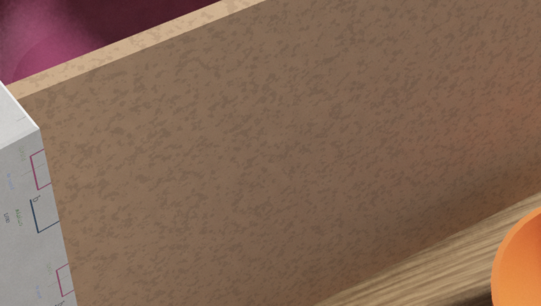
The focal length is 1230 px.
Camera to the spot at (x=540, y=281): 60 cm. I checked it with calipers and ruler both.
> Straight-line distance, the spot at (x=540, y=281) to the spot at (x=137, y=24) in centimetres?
I get 23.5 centimeters.
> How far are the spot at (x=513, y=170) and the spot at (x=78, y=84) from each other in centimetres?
It comes to 28.2 centimeters.
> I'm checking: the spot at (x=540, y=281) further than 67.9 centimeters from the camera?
no
